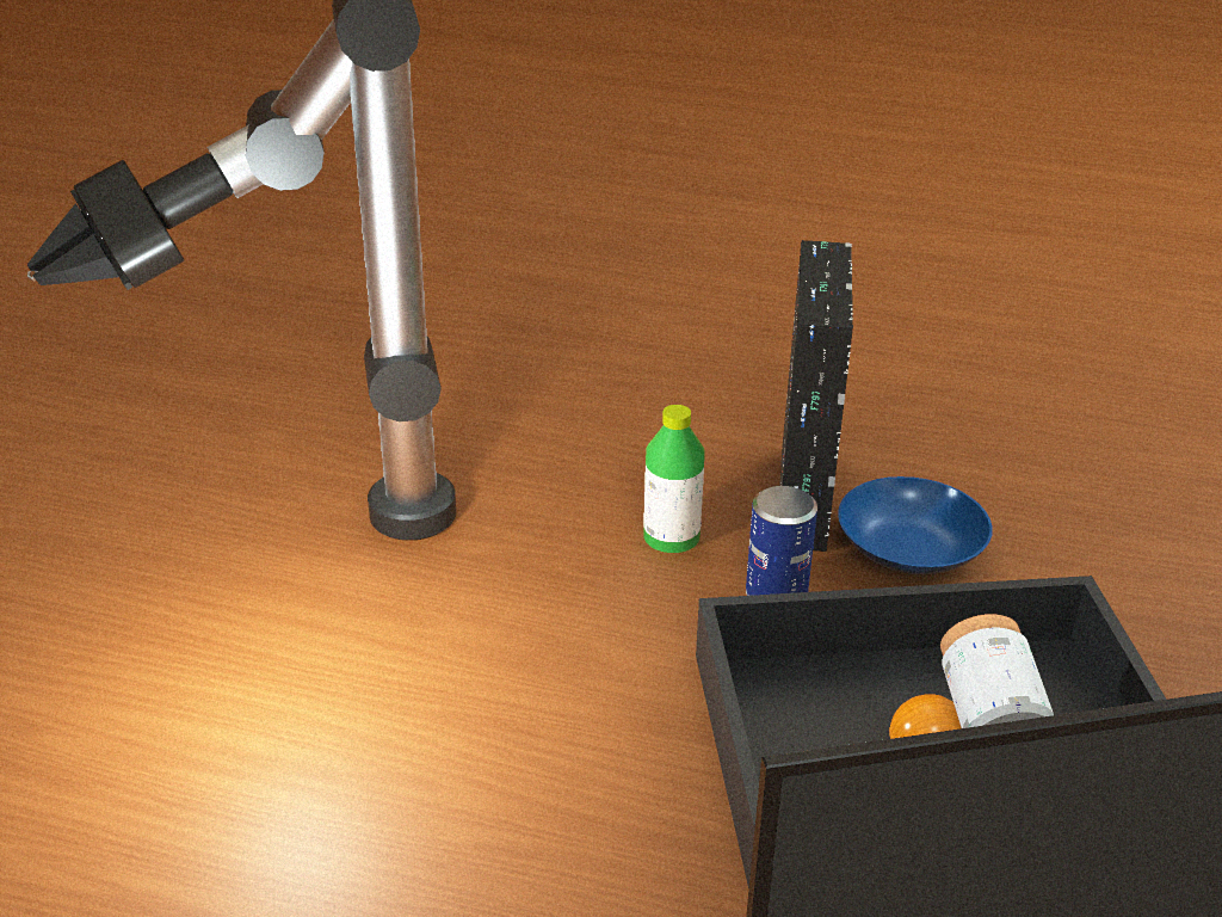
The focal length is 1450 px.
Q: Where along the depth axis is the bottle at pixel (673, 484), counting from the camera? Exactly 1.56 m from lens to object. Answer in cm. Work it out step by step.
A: Distance ≈ 156.0 cm (given)
Answer: 156.0 cm
